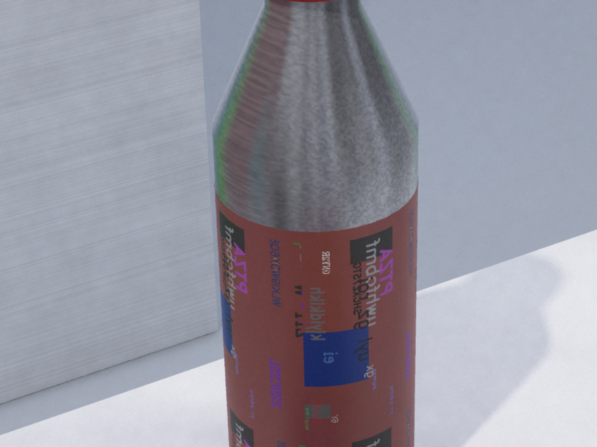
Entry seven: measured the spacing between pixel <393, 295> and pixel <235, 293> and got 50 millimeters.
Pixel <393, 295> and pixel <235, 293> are 50 millimeters apart.
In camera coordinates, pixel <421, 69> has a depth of 2708 millimeters.
